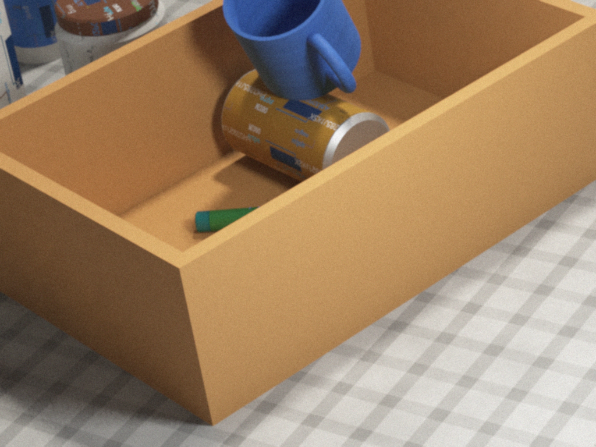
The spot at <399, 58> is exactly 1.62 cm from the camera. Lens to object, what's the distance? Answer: I think there's been a mix-up: it looks like 1.62 m, not 1.62 cm.
